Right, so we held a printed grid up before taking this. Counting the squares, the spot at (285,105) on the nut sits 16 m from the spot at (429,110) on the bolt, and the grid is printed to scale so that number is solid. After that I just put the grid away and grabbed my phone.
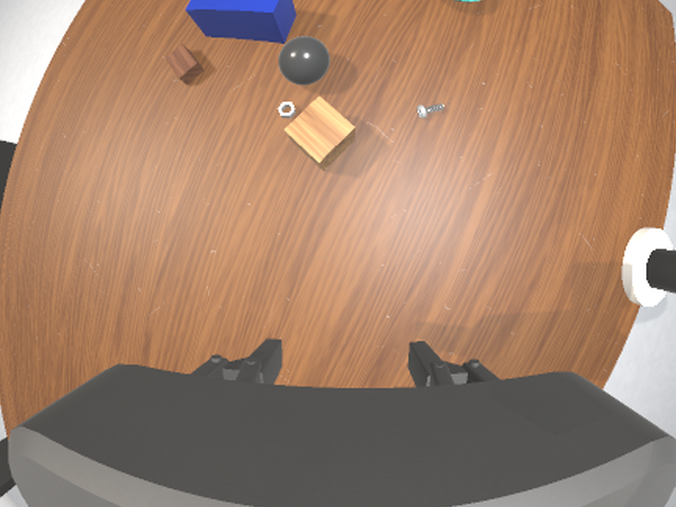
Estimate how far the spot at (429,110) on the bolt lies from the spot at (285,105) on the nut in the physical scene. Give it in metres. 16 m can't be right. It looks like about 0.122 m.
